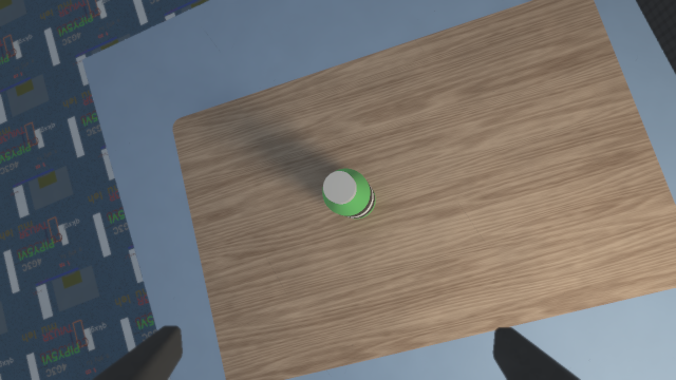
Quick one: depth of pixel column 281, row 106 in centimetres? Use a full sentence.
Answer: Seen from the camera, pixel column 281, row 106 lies at a depth of 54.2 centimeters.
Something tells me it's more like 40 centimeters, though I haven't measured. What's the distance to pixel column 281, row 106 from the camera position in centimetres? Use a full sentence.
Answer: Pixel column 281, row 106 sits 54.2 centimeters from the camera.
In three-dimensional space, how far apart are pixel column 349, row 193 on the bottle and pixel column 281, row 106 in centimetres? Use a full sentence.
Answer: Measured in 3D, the distance from pixel column 349, row 193 on the bottle to pixel column 281, row 106 is 21.9 centimeters.
